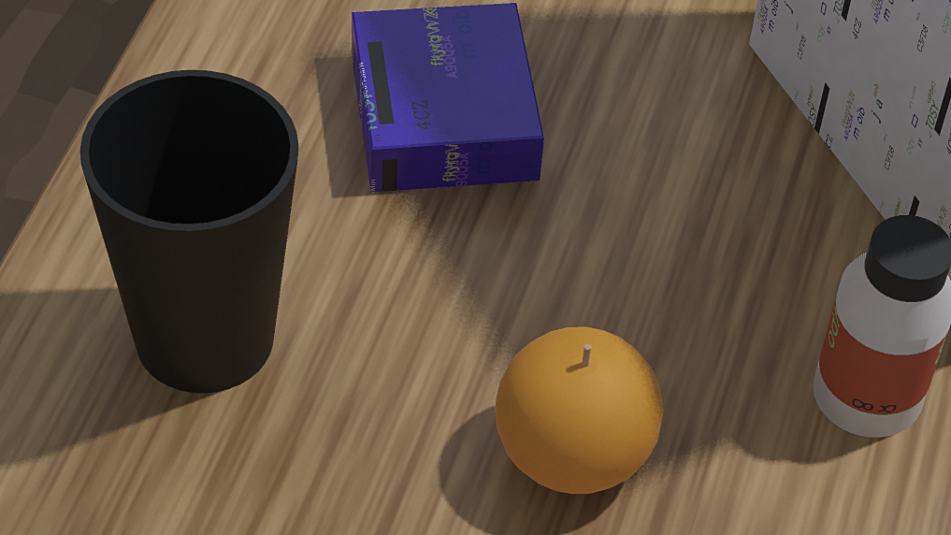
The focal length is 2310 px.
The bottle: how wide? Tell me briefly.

Somewhere near 4.2 centimetres.

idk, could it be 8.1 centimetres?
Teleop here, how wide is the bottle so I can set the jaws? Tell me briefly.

Somewhere near 4.2 centimetres.

